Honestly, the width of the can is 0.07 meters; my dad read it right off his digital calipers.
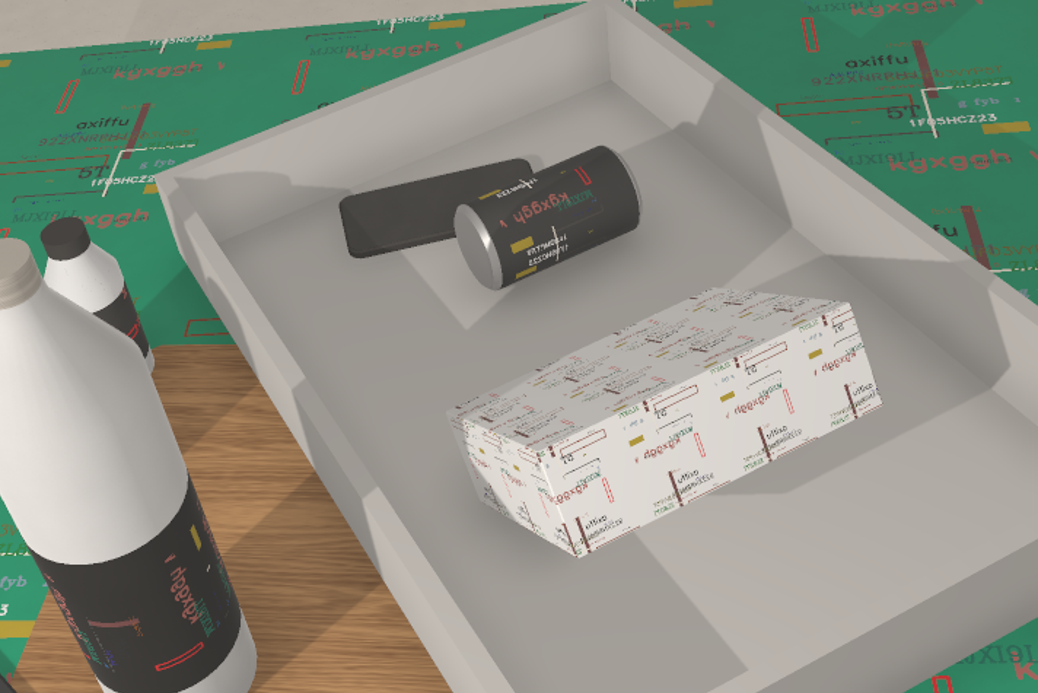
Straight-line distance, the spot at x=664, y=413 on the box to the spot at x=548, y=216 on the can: 0.31 meters.
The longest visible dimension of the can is 0.15 meters.
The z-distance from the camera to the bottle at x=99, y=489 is 0.74 meters.
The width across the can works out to 0.07 meters.
